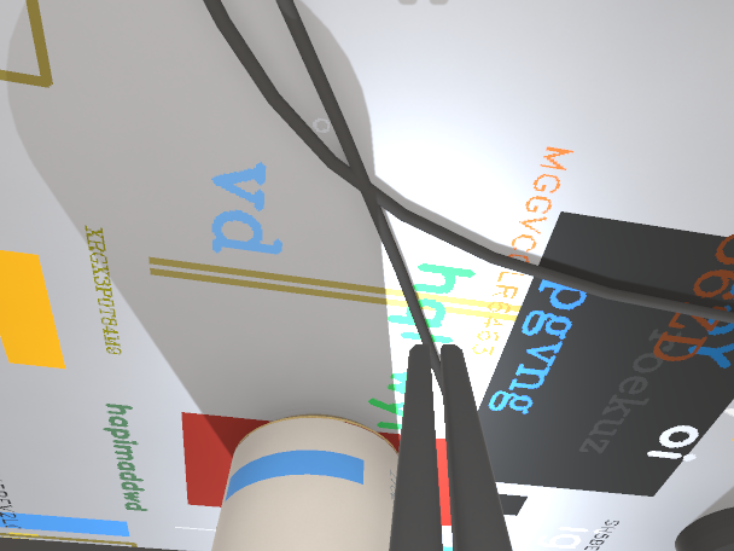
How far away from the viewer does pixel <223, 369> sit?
21 centimetres
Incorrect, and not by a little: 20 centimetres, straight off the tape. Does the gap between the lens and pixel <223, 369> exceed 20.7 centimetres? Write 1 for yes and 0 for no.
0
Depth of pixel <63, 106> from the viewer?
14.4 centimetres
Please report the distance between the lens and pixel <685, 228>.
16 centimetres
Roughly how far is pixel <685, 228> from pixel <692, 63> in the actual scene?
4.7 centimetres
